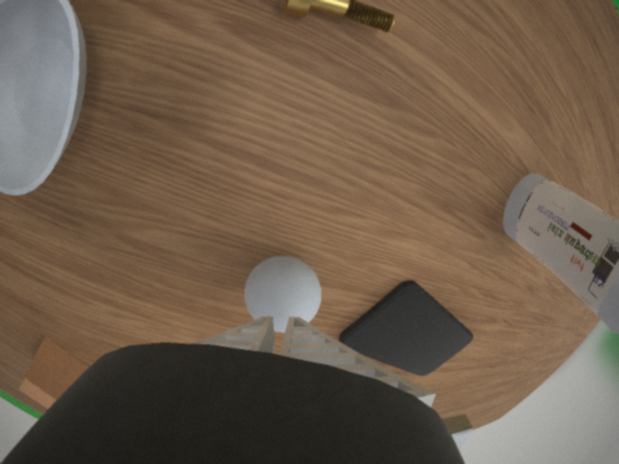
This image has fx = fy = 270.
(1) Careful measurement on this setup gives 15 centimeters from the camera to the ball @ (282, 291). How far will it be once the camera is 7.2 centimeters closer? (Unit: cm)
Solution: 7.8 centimeters
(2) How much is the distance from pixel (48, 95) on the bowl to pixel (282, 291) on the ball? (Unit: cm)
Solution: 20 centimeters
